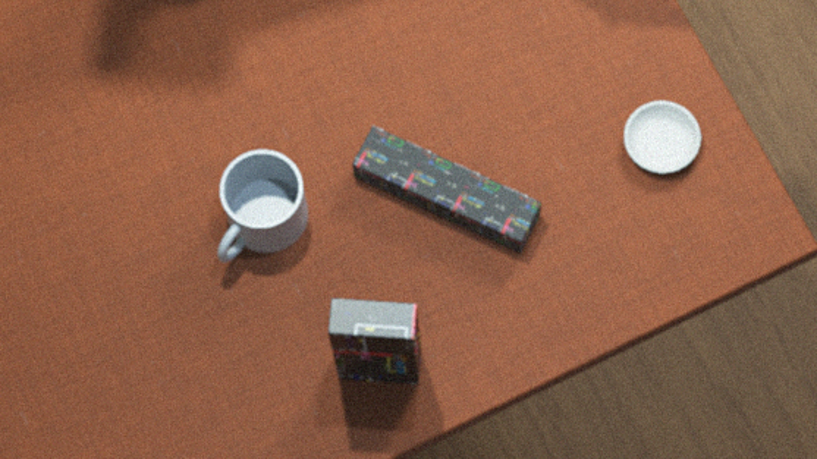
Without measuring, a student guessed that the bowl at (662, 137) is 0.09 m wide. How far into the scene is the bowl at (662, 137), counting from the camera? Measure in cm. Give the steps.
Actual span: about 7.9 cm
Opposite edges: (625, 136), (698, 136)
Apparent span = 698 - 625 = 73 px
Focal length: about 2520 px
Distance = focal length * actual span / apparent span = 2520 * 7.9 / 73 = 272.7 cm
